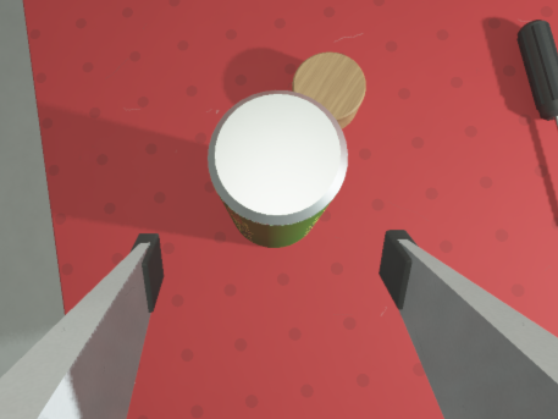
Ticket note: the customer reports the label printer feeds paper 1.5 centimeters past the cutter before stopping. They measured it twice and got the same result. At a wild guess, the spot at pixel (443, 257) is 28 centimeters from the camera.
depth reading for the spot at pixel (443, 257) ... 30.8 centimeters
